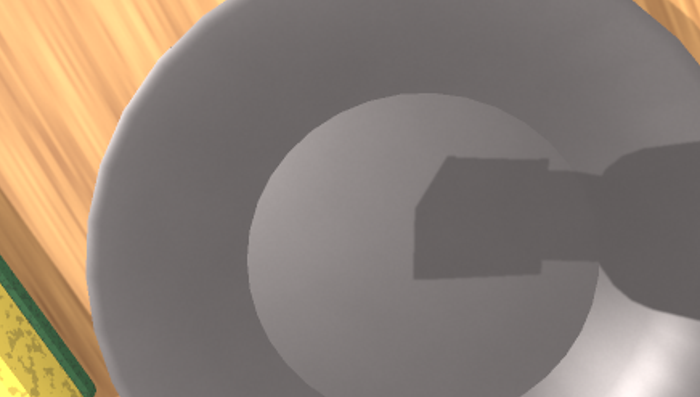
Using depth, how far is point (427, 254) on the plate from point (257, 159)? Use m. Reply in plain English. My estimate is 0.04 m.
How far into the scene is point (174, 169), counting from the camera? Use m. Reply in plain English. It's 0.18 m away.
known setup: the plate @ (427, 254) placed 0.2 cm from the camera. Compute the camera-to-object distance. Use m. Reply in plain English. It looks closer to 0.2 m, so I'd double-check that 0.2 cm.
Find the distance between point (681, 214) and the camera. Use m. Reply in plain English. Its depth is about 0.18 m.
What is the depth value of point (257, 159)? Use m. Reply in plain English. Depth: 0.19 m.
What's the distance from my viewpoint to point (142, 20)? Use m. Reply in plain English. About 0.19 m from the camera.
